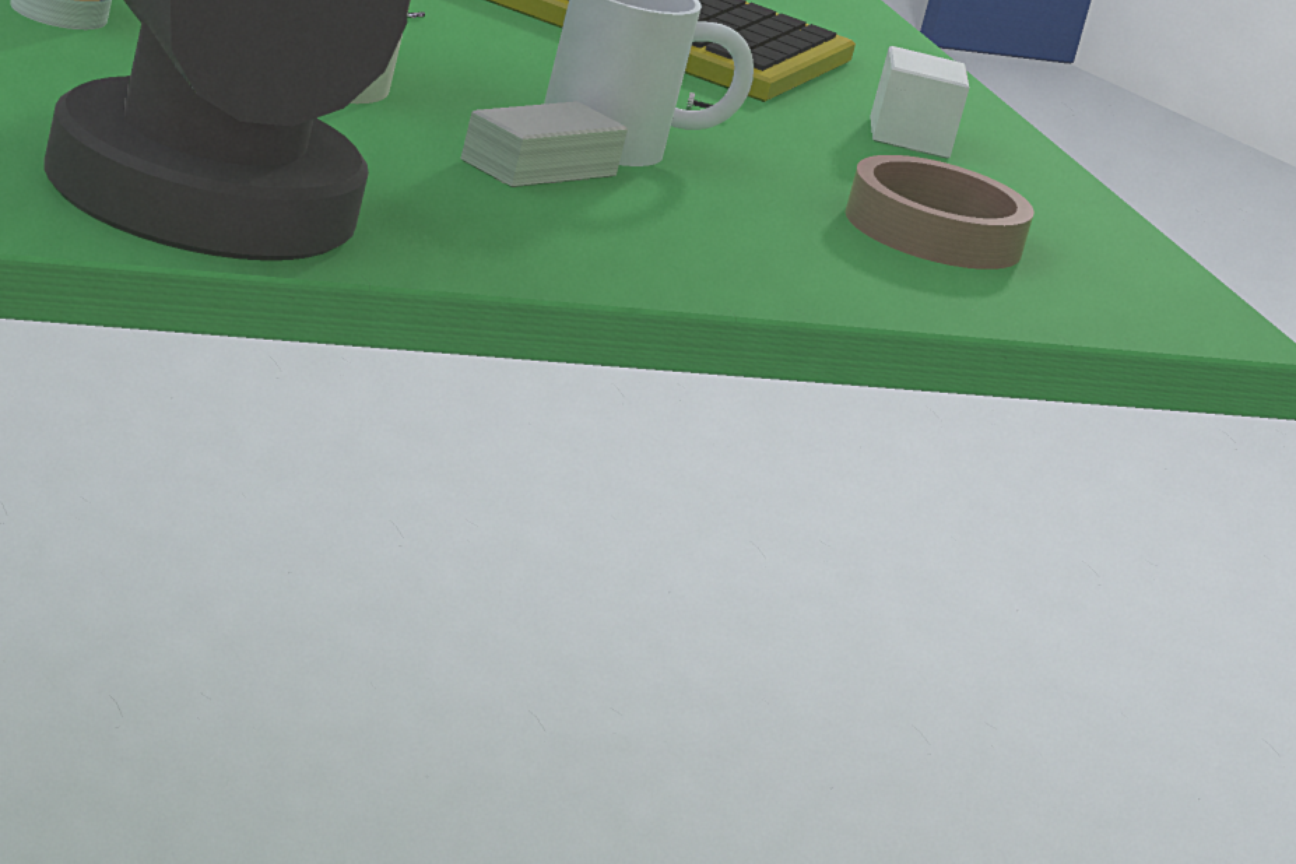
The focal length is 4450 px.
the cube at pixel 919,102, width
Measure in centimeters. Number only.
5
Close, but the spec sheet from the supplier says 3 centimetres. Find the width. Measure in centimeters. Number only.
3
